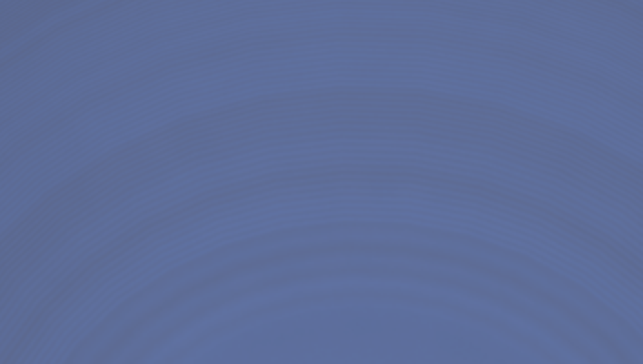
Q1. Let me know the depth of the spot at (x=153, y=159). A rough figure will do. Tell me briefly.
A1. Depth: 18 in.

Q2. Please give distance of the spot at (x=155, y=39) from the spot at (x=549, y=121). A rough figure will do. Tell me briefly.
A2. ~2 in

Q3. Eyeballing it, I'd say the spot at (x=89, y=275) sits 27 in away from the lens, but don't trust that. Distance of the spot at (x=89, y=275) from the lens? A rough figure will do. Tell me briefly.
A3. That's 18 in.

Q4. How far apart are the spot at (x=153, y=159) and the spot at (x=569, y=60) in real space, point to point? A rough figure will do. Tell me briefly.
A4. Around 2 in.

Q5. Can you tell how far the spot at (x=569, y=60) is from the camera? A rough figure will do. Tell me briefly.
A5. Roughly 18 in.

